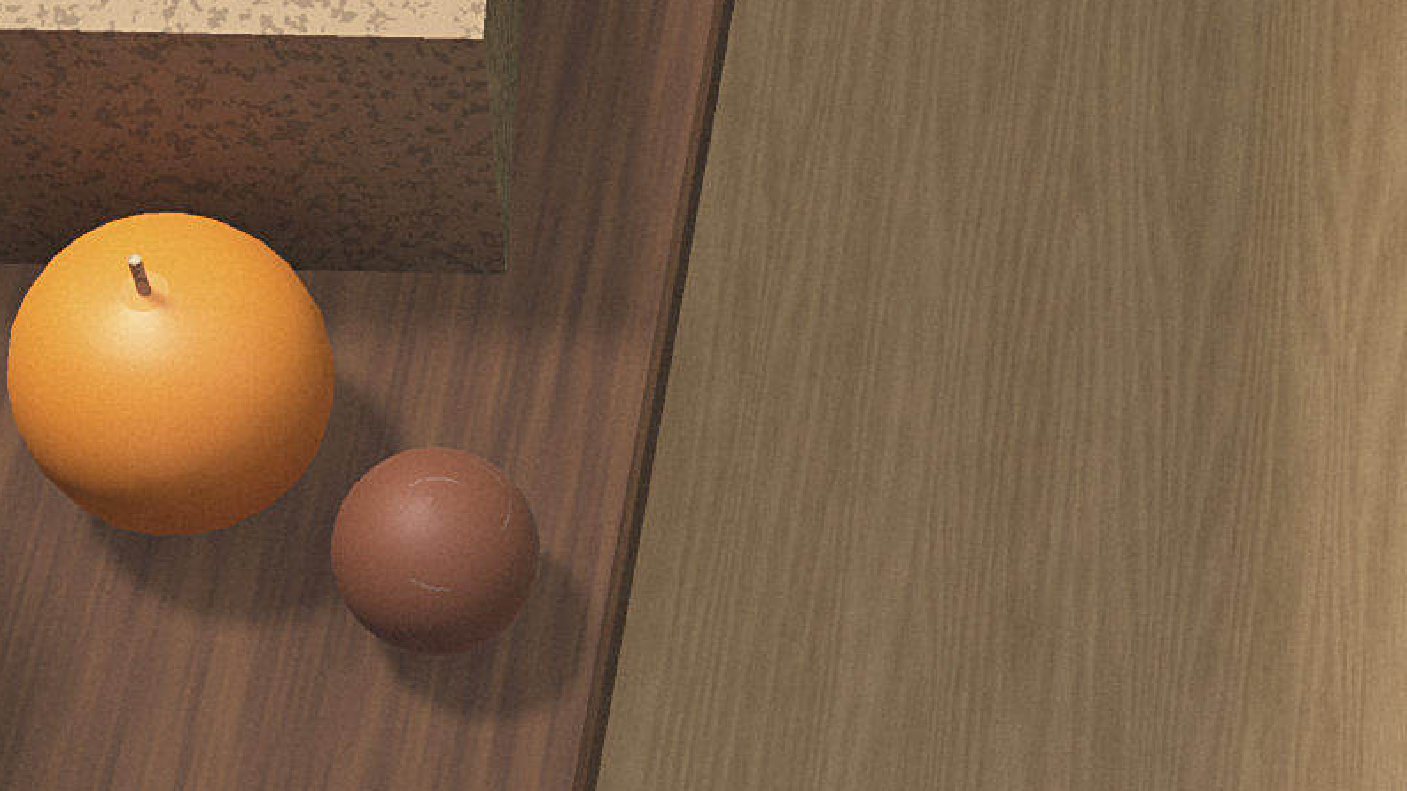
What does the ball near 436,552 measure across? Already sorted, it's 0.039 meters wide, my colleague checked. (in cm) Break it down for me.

Actual size = 3.9 cm, as given
Answer: 3.9 cm
